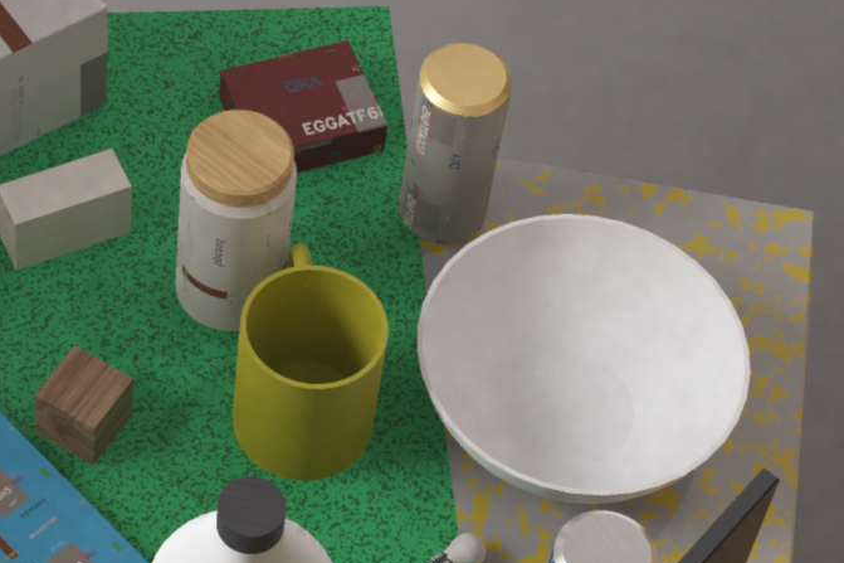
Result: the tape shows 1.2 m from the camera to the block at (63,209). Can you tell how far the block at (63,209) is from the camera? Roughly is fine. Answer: That's 1.2 m.
